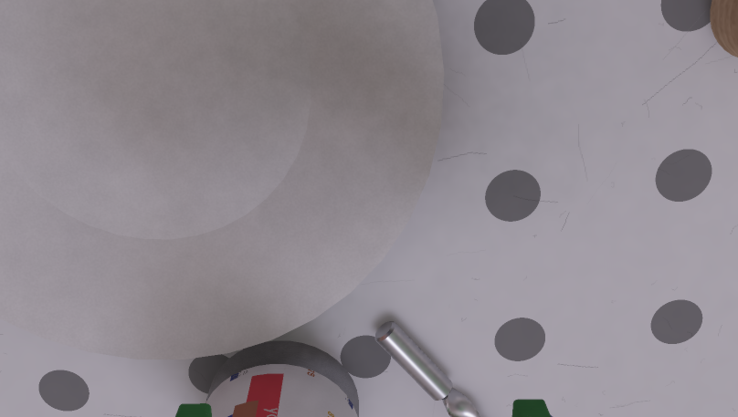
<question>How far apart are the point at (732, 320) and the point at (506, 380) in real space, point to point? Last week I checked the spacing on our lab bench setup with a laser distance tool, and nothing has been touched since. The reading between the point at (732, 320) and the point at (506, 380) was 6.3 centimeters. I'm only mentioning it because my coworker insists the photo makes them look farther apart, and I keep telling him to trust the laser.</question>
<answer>6.3 centimeters</answer>
